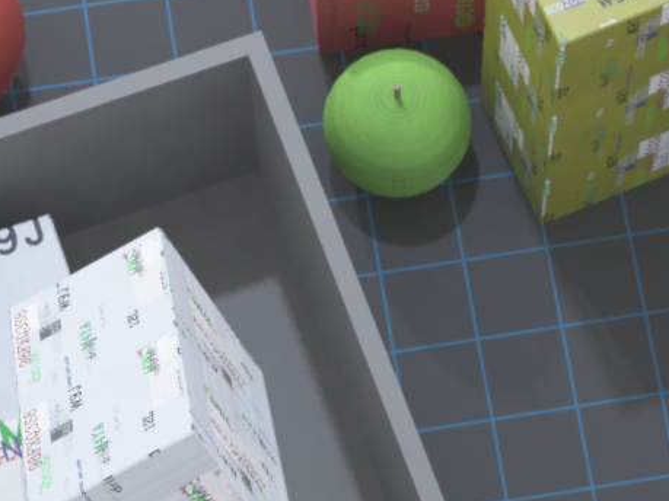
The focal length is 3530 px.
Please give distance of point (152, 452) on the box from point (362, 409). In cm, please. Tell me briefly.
Straight-line distance, point (152, 452) on the box to point (362, 409): 21.6 cm.
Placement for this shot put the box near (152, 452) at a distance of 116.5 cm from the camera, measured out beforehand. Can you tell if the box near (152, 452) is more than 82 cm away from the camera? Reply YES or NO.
YES.
